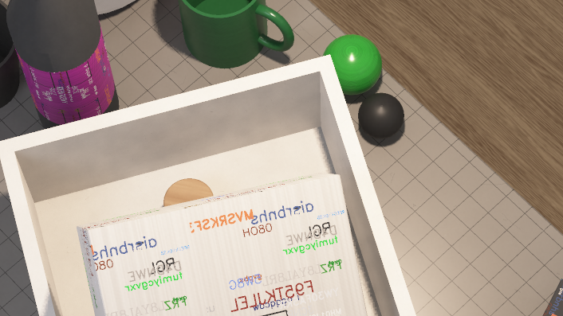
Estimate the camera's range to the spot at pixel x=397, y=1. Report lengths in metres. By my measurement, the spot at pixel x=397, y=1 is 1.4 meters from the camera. 1.4 meters
